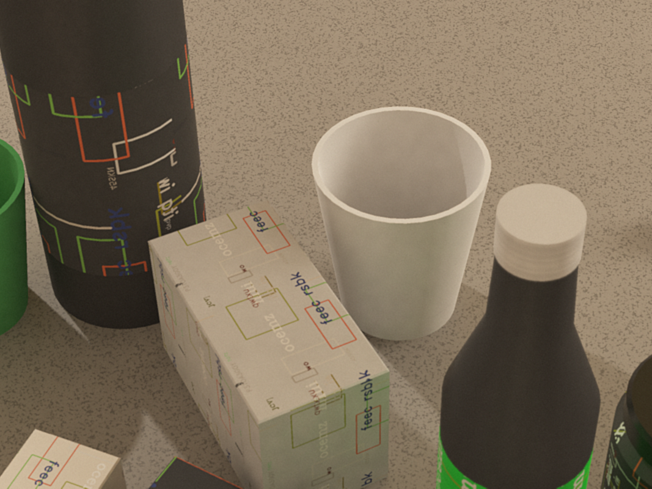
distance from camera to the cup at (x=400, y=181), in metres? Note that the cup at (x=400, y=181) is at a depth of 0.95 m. 0.95
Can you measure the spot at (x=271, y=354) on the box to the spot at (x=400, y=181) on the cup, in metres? 0.201
